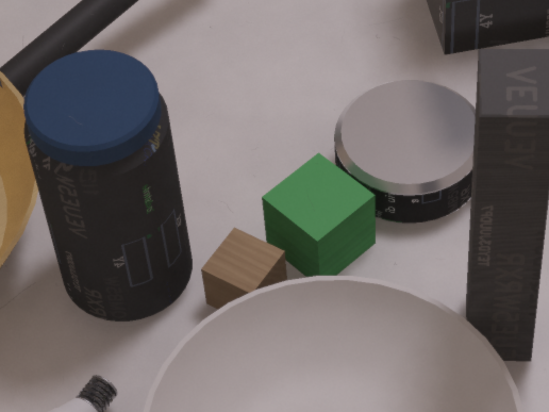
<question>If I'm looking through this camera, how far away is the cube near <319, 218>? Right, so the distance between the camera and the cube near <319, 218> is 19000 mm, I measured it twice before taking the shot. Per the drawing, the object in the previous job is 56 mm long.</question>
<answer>That 19000 mm doesn't fit this picture. I'd estimate 925 mm.</answer>
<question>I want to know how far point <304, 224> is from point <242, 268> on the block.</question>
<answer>41 mm</answer>
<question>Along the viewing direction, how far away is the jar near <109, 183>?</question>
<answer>844 mm</answer>
